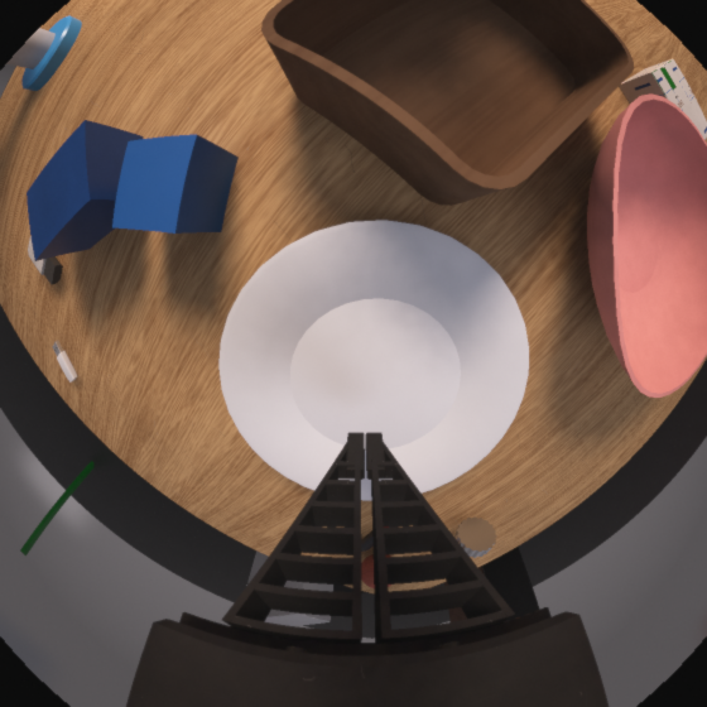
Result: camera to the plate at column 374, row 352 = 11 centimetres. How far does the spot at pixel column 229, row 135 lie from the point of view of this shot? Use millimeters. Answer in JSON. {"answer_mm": 79}
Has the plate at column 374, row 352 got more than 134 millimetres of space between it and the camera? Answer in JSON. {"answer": false}
